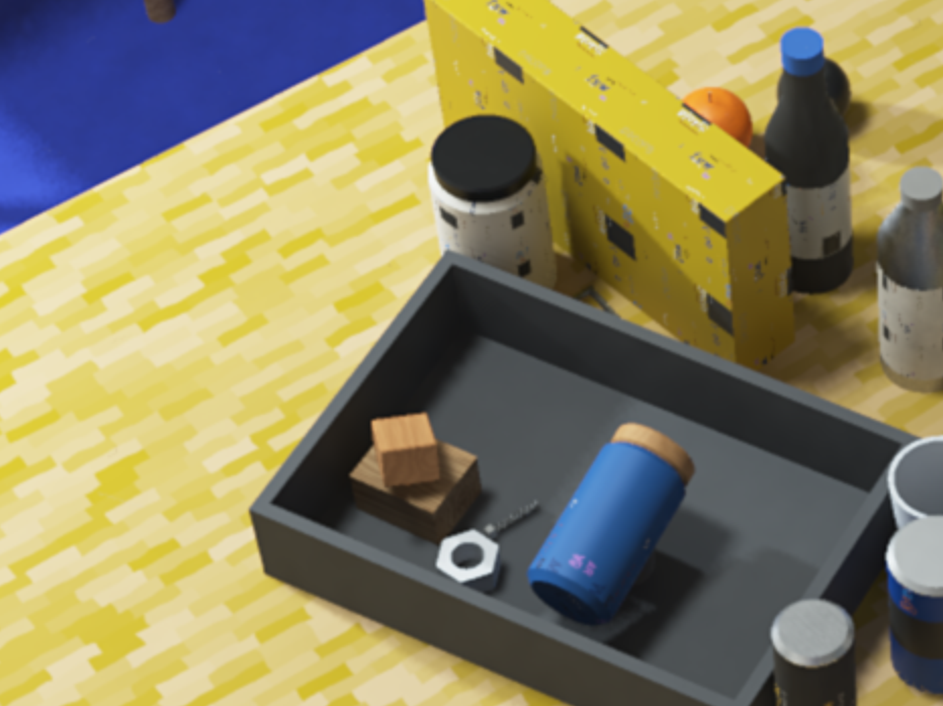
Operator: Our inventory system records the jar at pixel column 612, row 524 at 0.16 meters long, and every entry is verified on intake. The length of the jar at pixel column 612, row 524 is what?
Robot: 0.16 meters.
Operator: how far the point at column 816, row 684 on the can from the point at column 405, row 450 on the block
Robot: 0.41 meters.
